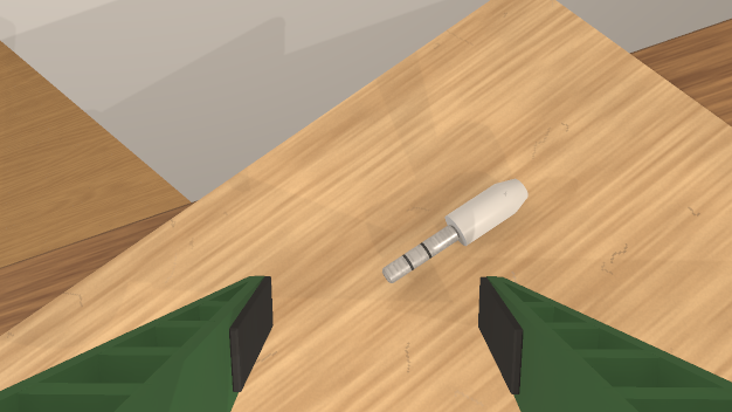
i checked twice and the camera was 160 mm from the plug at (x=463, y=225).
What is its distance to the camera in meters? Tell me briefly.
The distance between the lens and the plug at (x=463, y=225) is 0.16 meters.
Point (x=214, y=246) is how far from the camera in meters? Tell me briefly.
Measured from the camera, point (x=214, y=246) is 0.184 meters away.
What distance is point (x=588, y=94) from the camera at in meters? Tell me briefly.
The camera sees point (x=588, y=94) at a depth of 0.188 meters.
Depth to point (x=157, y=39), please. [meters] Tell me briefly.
Point (x=157, y=39) sits 0.419 meters from the camera.
